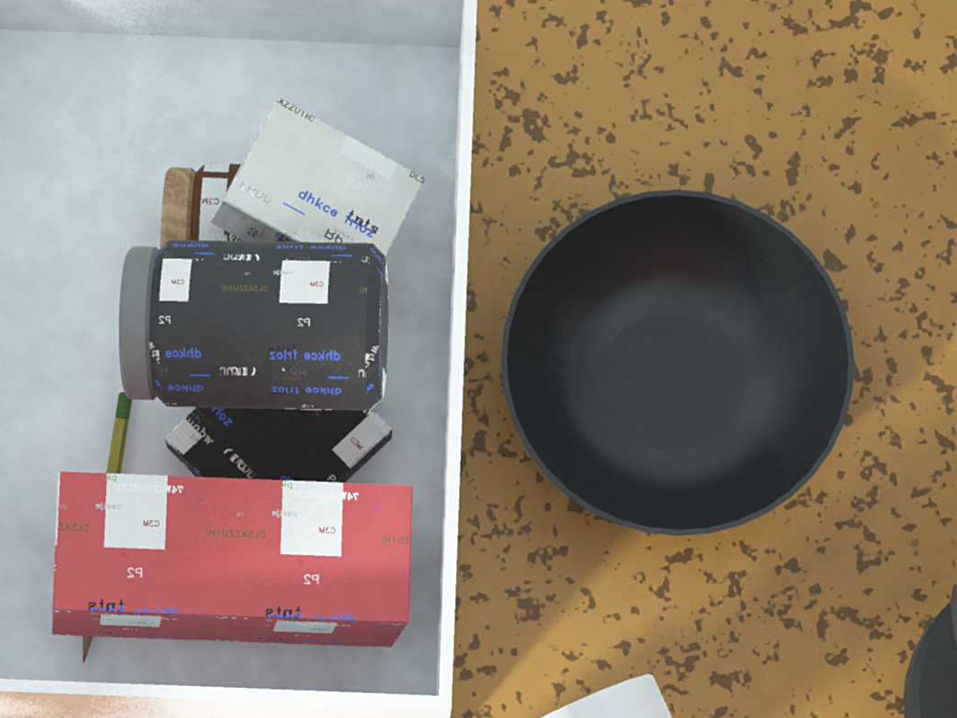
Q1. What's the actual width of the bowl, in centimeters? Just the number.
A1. 18

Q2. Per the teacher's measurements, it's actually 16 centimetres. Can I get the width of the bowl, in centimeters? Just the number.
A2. 16

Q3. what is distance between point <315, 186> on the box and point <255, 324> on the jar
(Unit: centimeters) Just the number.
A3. 10

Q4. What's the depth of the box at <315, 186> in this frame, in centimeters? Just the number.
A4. 175

